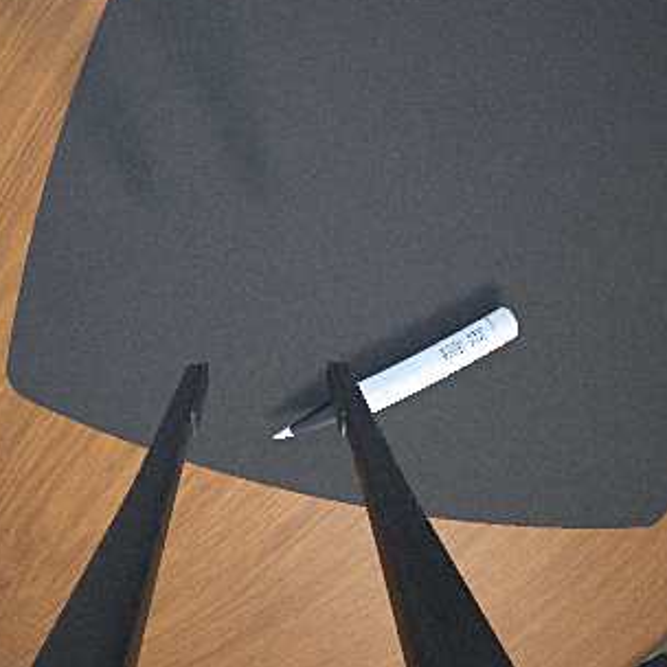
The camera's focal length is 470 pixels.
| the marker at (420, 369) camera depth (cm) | 16.4 |
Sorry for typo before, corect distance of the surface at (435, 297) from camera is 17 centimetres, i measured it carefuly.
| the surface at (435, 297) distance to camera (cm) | 17 |
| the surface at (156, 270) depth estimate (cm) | 15.1 |
